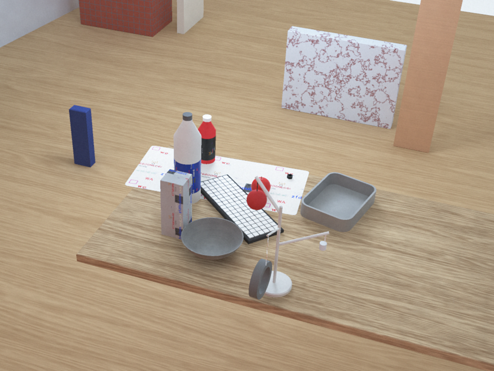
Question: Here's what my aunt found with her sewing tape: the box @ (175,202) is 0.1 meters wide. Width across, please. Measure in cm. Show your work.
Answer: Physical size ≈ 10.0 cm, as given
No estimate is needed, so the answer is 10.0 cm.
